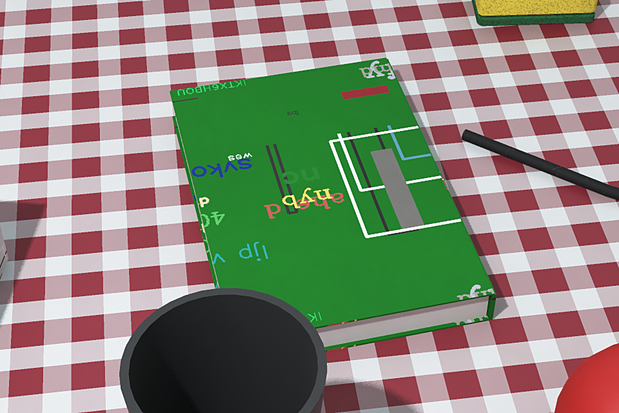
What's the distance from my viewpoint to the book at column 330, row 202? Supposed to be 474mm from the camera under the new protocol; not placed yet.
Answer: 587mm.
